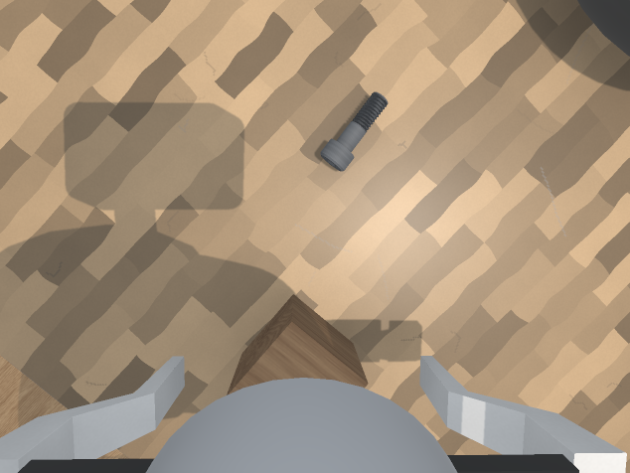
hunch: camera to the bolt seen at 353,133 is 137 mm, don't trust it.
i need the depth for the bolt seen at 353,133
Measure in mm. 141 mm
